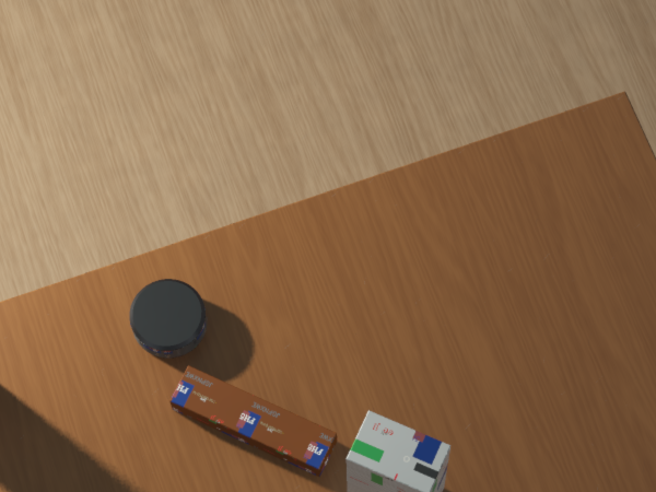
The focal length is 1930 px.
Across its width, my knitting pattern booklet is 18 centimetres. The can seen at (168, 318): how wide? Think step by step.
Depth ~ 214.6 cm
Edge pixels: (132, 330), (203, 306)
Span in the image = sqrt((203 - 132)**2 + (330 - 306)**2) = 75 px
Real span = depth * span in the image / focal length = 214.6 * 75 / 1930 = 8.3 cm
